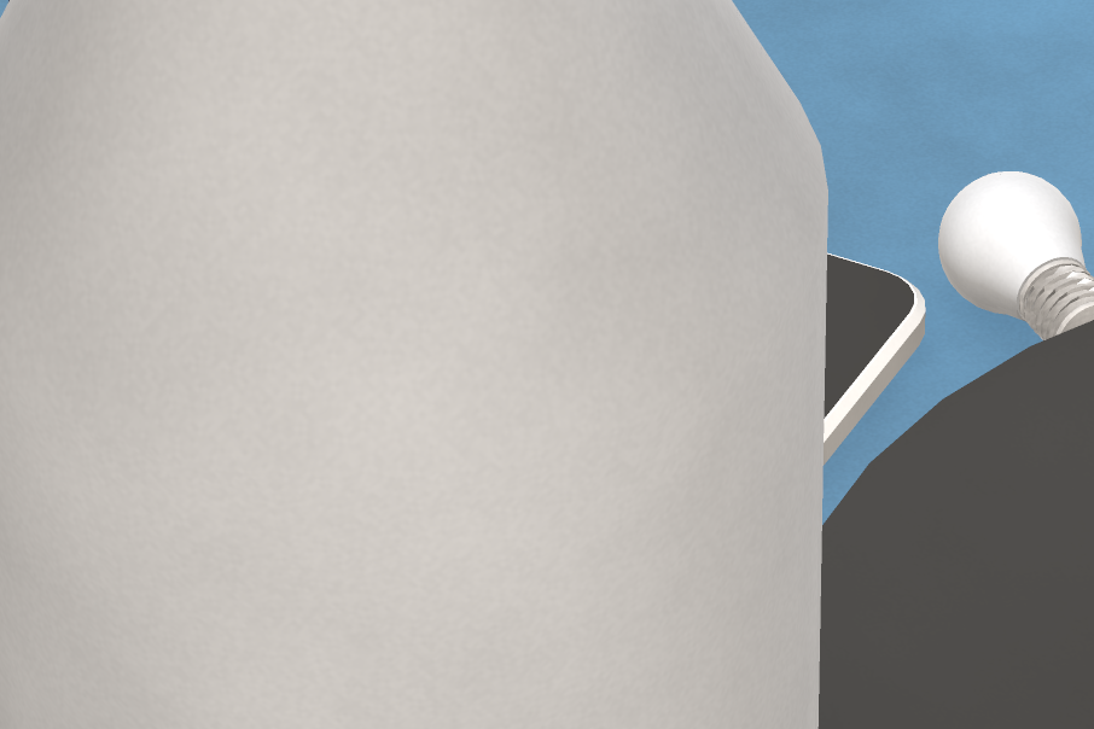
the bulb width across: 2.4 cm
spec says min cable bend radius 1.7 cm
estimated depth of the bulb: 79.7 cm
